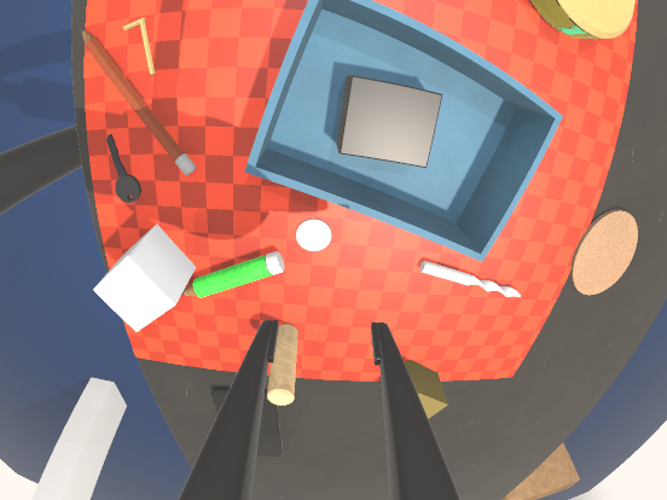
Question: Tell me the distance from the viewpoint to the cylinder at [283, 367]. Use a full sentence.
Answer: The z-distance from the camera to the cylinder at [283, 367] is 227 millimeters.

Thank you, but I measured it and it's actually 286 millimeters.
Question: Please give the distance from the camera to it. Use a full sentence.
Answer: The cylinder at [283, 367] has a depth from the camera of 286 millimeters.

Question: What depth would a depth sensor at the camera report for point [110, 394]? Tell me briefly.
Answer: The depth of point [110, 394] is 1654 millimeters.

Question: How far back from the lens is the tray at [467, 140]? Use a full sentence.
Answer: The camera sees the tray at [467, 140] at a depth of 253 millimeters.

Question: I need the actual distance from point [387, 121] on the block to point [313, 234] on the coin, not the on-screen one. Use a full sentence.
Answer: The direct distance between point [387, 121] on the block and point [313, 234] on the coin works out to 120 millimeters.

